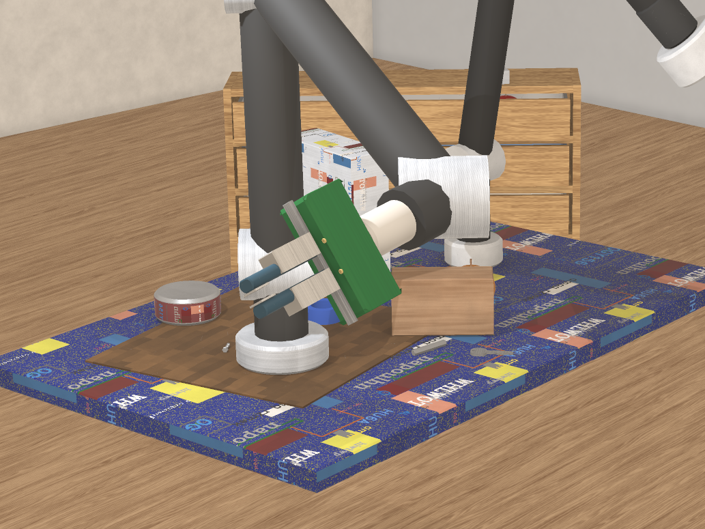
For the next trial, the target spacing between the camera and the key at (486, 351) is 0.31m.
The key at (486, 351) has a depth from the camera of 2.57m.
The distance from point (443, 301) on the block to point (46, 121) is 4.09m.
